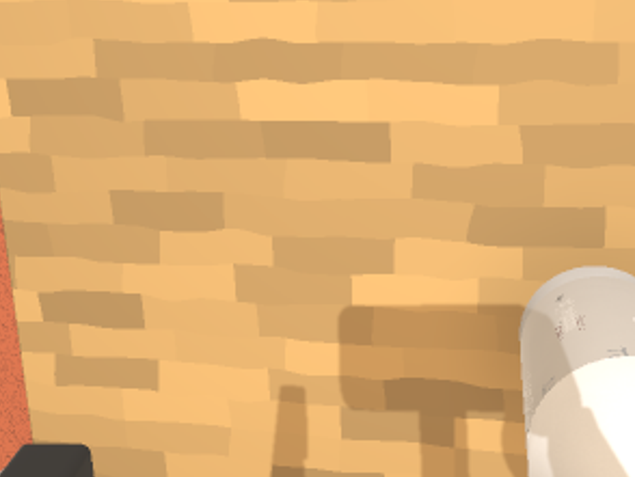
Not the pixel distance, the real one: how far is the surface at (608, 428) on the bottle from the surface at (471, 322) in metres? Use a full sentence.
From the surface at (608, 428) on the bottle to the surface at (471, 322) it is 0.13 m.
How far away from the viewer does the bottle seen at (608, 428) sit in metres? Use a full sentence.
The range from the camera to the bottle seen at (608, 428) is 0.182 m.
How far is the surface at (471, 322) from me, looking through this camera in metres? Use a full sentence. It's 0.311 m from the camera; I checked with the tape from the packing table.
Relative to the camera, the surface at (471, 322) sits at a depth of 0.311 m.
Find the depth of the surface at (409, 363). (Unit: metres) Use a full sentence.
The distance from the camera to the surface at (409, 363) is 0.322 m.
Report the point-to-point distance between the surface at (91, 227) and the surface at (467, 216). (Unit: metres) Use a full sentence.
The direct distance between the surface at (91, 227) and the surface at (467, 216) works out to 0.169 m.
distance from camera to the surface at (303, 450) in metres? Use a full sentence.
The distance between the lens and the surface at (303, 450) is 0.345 m.
